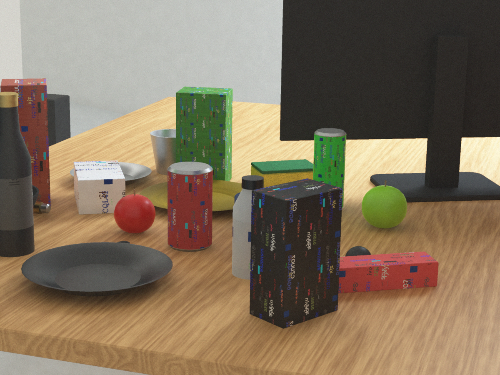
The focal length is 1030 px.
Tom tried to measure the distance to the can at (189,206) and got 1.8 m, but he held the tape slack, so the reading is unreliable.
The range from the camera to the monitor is 1.81 m.
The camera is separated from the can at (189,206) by 1.49 m.
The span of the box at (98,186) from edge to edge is 0.09 m.
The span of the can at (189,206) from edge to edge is 0.06 m.
